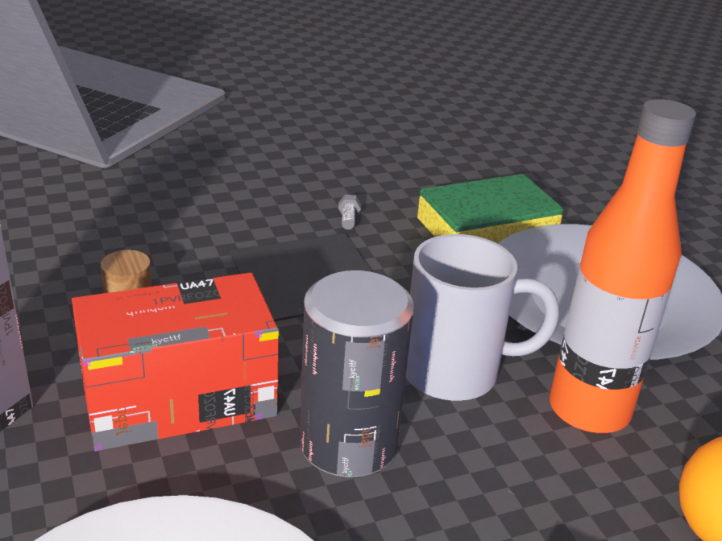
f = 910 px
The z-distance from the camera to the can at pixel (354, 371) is 53.7 centimetres.
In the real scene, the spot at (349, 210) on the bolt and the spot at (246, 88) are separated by 34.1 centimetres, point to point.
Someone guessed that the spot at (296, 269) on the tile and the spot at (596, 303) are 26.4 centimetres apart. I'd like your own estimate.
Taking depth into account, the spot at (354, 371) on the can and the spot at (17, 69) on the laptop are 50.9 centimetres apart.
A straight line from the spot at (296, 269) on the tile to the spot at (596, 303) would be 28.6 centimetres long.
